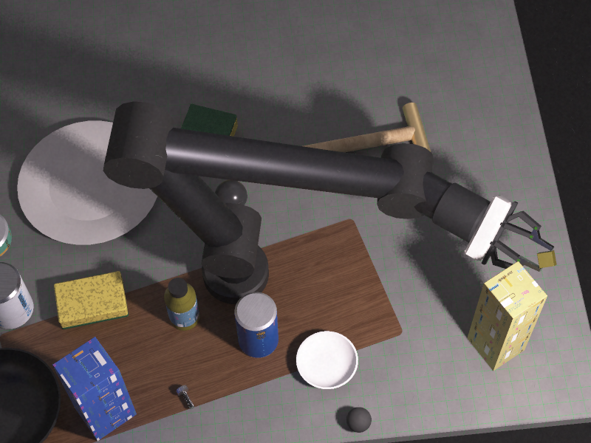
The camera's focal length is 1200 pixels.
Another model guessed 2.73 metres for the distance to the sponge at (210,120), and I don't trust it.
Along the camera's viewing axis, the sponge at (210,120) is 2.14 metres out.
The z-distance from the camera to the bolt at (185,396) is 1.92 metres.
